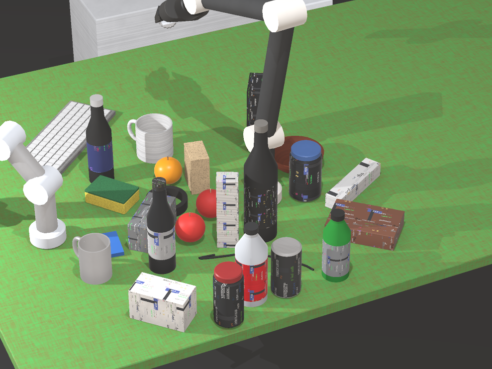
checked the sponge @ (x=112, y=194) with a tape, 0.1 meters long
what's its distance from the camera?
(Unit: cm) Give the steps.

Physical span ≈ 10.0 cm, as given
Edge pixels: (87, 187), (136, 202)
Span in the image = sqrt((136 - 87)^2 + (202 - 187)^2) = 51 px
Focal length ≈ 1490 px
Depth = focal length * physical span / span in the image = 1490 * 10.0 / 51 = 292.2 cm
